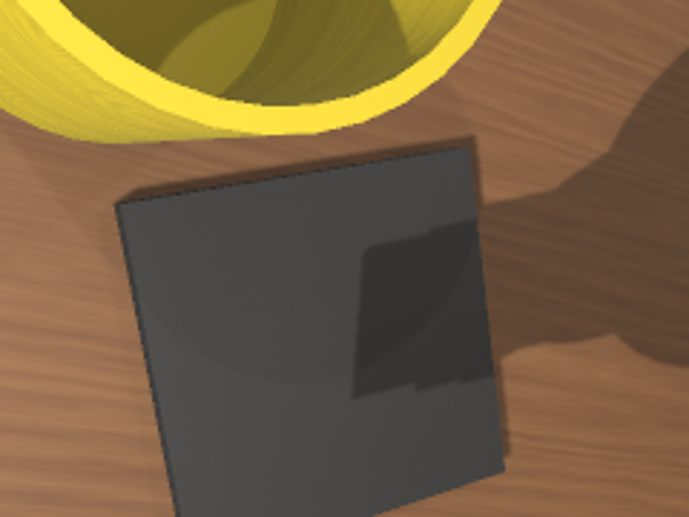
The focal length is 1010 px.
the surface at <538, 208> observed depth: 22.3 cm
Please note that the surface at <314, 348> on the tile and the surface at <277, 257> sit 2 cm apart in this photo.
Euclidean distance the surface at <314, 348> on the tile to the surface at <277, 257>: 2 cm
